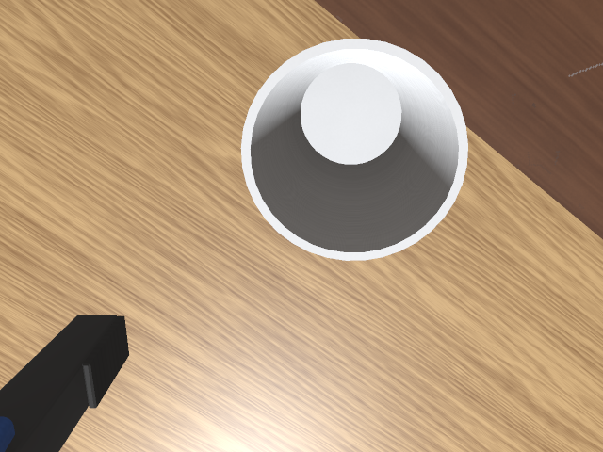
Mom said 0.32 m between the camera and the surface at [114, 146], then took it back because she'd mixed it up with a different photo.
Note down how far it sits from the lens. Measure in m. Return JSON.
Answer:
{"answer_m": 0.28}
